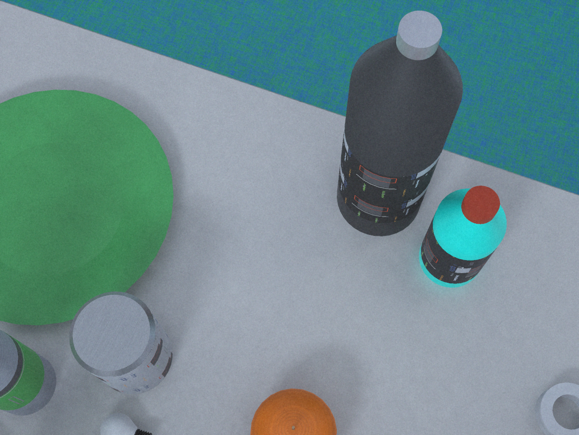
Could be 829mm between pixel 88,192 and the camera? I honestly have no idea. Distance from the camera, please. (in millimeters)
855mm
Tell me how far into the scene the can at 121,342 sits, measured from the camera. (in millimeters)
692mm
